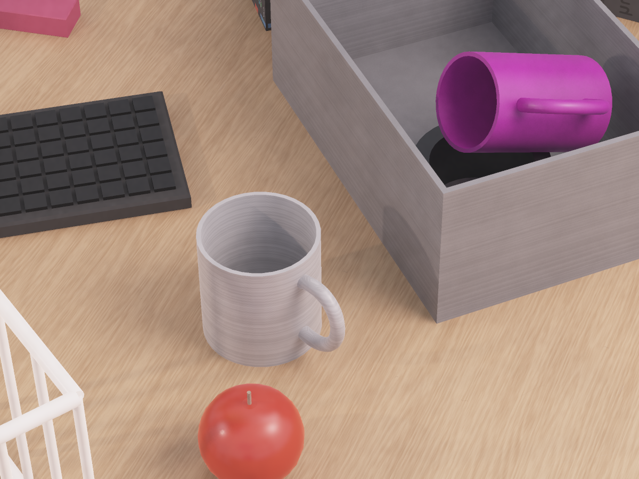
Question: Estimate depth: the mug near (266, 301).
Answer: 1.155m.

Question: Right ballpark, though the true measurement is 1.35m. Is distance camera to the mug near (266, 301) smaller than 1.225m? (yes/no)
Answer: no

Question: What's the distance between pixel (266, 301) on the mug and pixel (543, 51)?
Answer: It comes to 0.44m.

